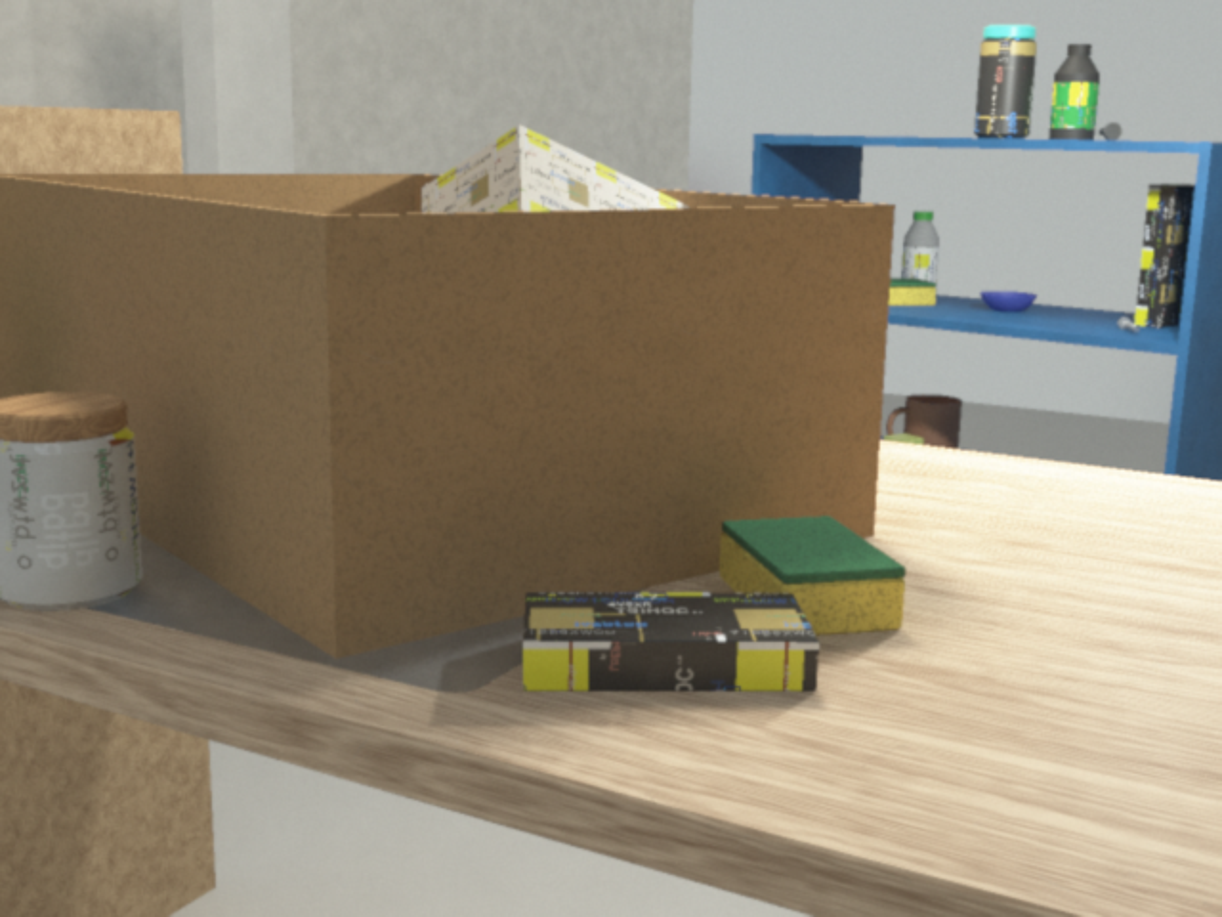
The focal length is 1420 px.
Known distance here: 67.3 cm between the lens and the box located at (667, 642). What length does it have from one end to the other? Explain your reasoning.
Distance from the camera = 67.3 cm (as stated)
Edges: (524, 641), (818, 641)
Apparent span = 818 − 524 = 294 px
Actual span = distance from the camera × apparent span / focal length = 67.3 × 294 / 1420 = 13.9 cm
